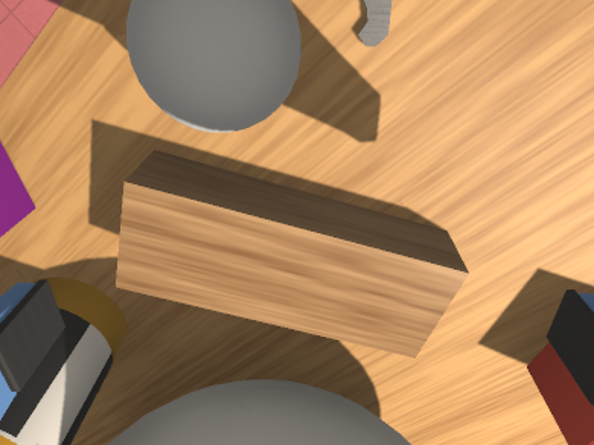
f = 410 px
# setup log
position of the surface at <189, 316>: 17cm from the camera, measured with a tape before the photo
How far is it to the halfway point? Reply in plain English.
Going by the figure you gave, it's 8.5cm.
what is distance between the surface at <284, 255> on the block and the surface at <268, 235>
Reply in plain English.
The direct distance between the surface at <284, 255> on the block and the surface at <268, 235> works out to 0.8cm.
